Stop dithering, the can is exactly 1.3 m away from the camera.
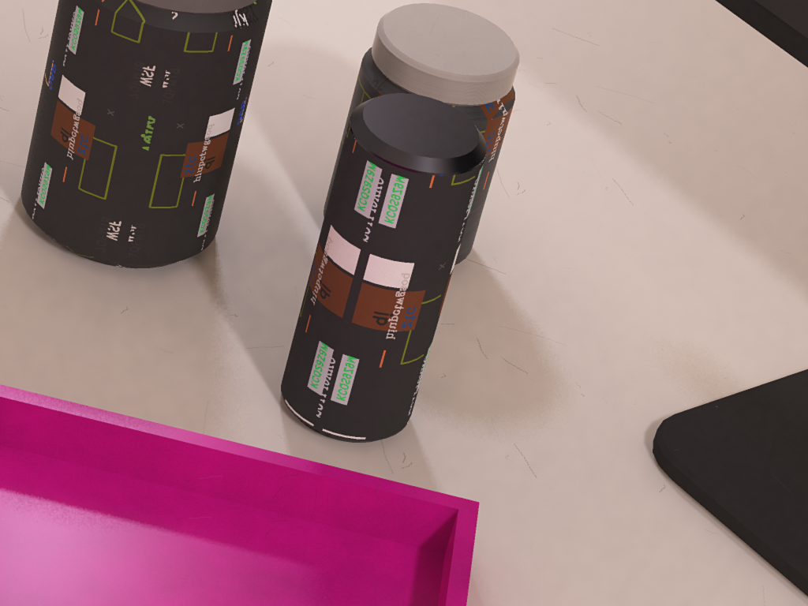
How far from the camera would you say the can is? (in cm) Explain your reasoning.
Distance ~ 130.0 cm (from the question)
There's nothing to calculate: the depth is 130.0 cm.
